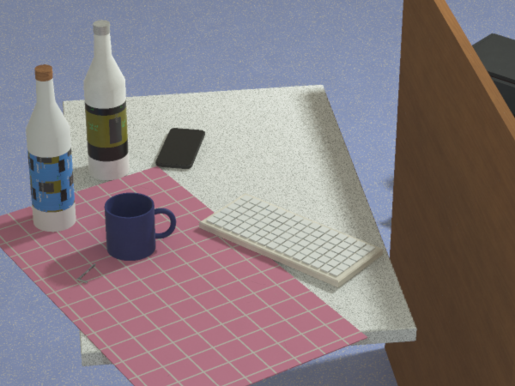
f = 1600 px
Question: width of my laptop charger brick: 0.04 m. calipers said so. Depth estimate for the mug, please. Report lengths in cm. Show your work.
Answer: Actual span ~ 12.2 cm
Endpoints: (106, 226), (175, 226)
Span in pixels = 175 - 106 = 69 px
Depth = focal length * actual span / span in pixels = 1600 * 12.2 / 69 = 282.9 cm
